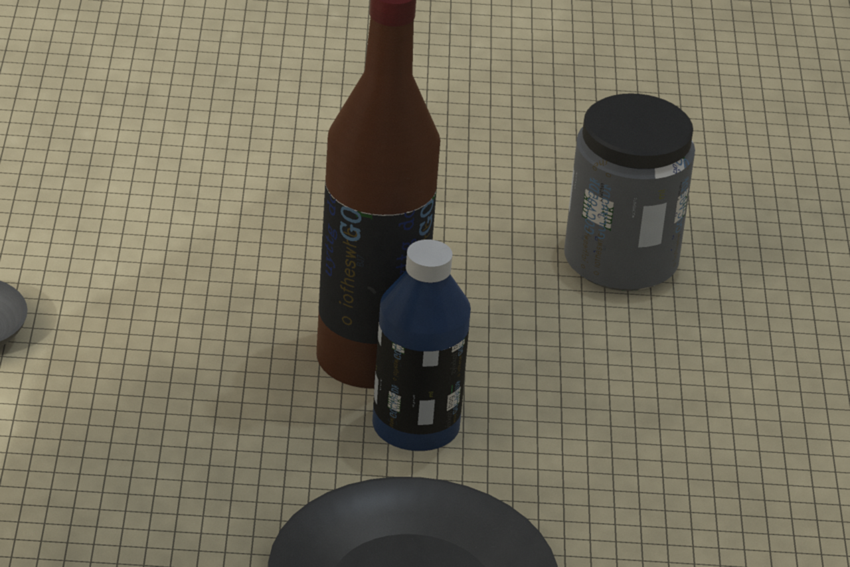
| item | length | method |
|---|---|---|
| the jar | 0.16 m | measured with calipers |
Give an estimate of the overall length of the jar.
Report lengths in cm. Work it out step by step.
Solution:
Real span = 16.0 cm (as stated)
Answer: 16.0 cm
